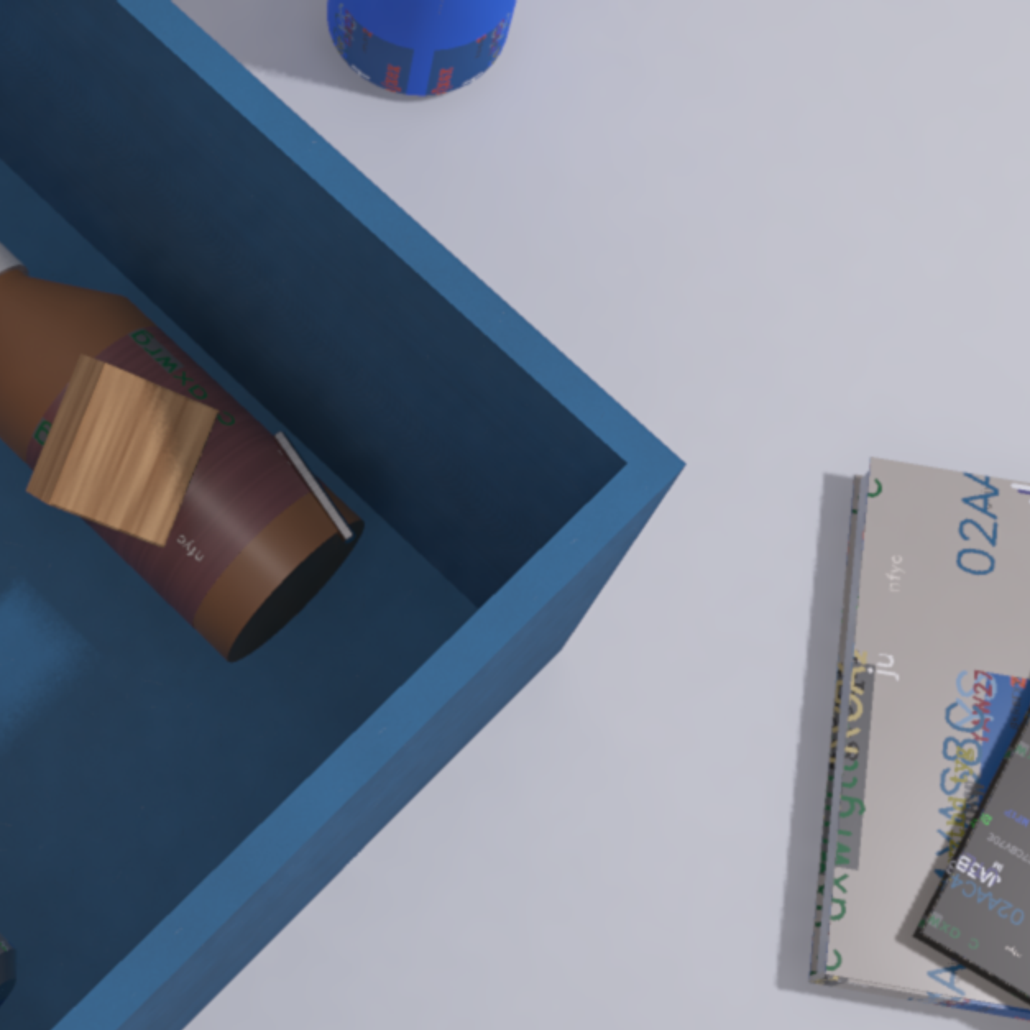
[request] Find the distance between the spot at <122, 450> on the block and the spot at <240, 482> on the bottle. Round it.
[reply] Around 4 cm, point to point.
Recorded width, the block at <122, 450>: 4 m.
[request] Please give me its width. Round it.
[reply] It looks closer to 4 cm, so I'd double-check that 4 m.
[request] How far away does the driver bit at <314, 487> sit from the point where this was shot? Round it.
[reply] 58 cm.
